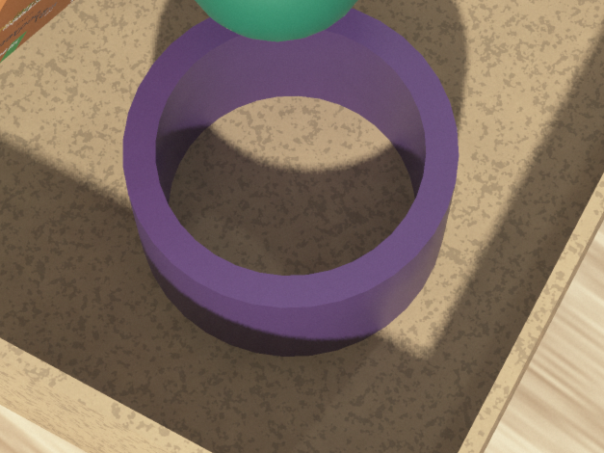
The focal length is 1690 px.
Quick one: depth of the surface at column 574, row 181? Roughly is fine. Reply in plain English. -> The surface at column 574, row 181 is at a depth of 52cm.
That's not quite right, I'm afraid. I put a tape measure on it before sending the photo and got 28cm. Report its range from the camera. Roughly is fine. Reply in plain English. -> In camera coordinates, the surface at column 574, row 181 has a depth of 28cm.
